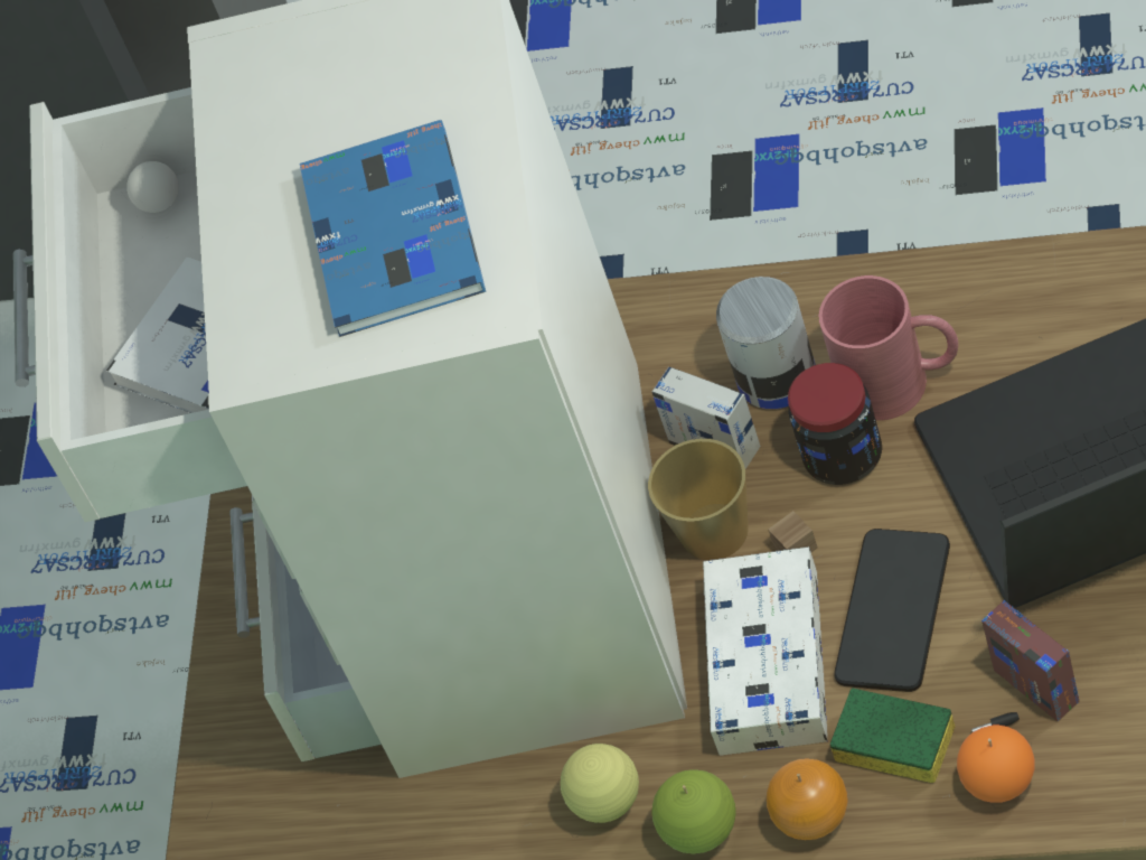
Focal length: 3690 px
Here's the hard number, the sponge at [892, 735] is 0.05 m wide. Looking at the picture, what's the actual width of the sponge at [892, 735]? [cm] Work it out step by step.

Real size = 5.0 cm (your figure)
There's nothing to calculate: the width is 5.0 cm.
